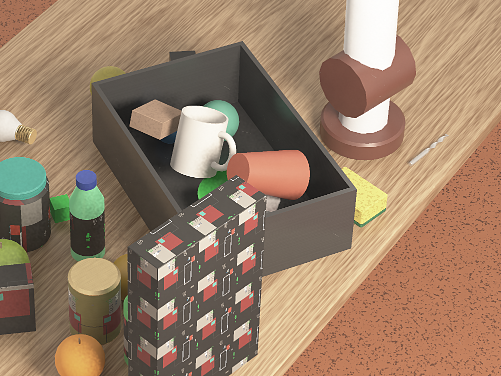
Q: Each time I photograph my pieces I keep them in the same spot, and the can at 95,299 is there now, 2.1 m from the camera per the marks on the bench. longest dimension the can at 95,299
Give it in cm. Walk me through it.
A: Depth = 210.0 cm (as stated)
Edges: (94, 258), (95, 338)
Size in pixels = sqrt((95 - 94)^2 + (338 - 258)^2) = 80 px
Focal length ≈ 1970 px
Actual size = depth * size in pixels / focal length = 210.0 * 80 / 1970 = 8.5 cm
